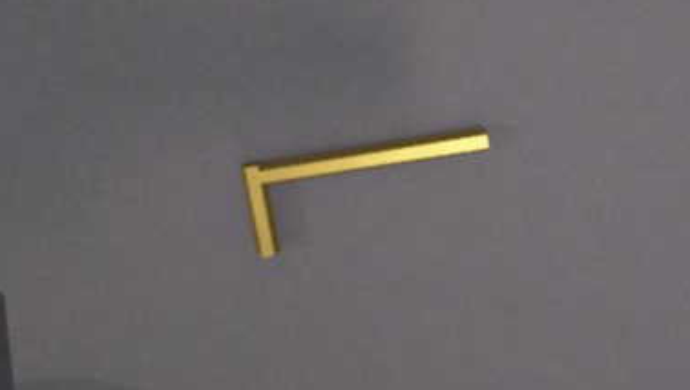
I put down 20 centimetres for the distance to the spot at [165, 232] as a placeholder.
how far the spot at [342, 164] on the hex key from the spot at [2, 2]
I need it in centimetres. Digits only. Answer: 10
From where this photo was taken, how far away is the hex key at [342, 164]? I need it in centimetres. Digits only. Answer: 27
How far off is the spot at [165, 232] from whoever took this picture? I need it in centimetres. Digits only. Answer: 28
